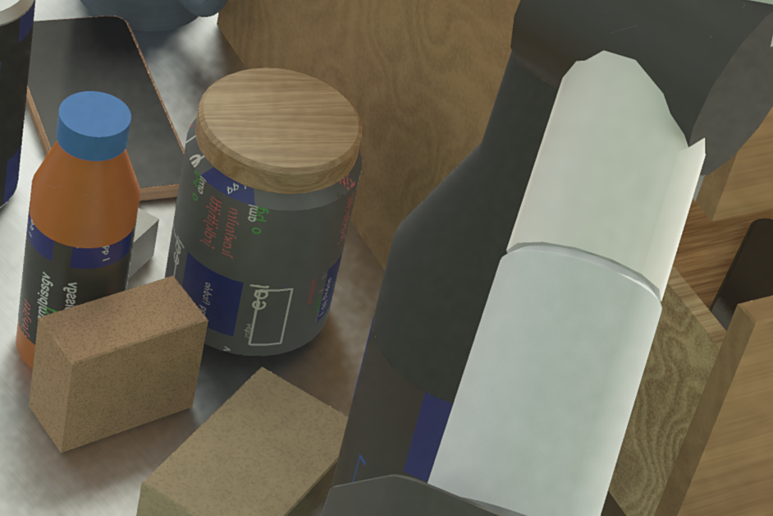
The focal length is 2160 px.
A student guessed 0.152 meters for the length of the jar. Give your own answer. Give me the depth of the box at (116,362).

About 0.914 meters.

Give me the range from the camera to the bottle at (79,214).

About 0.905 meters.

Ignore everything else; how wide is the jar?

About 0.077 meters.

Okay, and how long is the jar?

About 0.131 meters.

